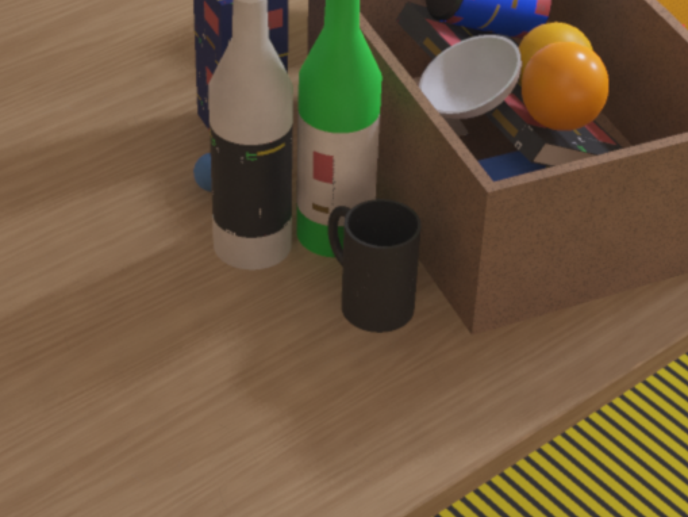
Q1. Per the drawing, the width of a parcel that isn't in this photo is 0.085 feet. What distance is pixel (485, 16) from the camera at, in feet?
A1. 5.5 feet.

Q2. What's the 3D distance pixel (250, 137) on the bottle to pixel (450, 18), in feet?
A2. 1 foot.

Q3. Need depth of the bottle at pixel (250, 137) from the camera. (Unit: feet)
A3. 4.9 feet.

